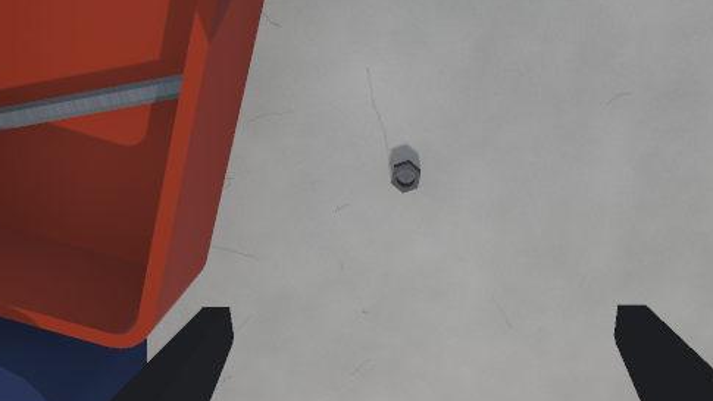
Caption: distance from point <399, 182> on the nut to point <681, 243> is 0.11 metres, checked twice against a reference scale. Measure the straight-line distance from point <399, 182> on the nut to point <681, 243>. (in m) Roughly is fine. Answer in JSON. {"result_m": 0.11}
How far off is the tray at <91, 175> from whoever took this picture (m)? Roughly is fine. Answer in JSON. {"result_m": 0.23}
